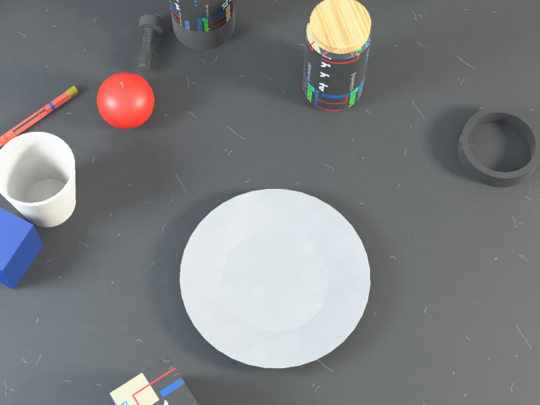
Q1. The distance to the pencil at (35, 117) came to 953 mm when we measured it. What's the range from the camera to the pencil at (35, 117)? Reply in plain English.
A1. You said it's 953 mm.

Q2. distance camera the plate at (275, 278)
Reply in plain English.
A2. Depth: 898 mm.

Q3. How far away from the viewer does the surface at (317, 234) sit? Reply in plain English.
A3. 911 mm.

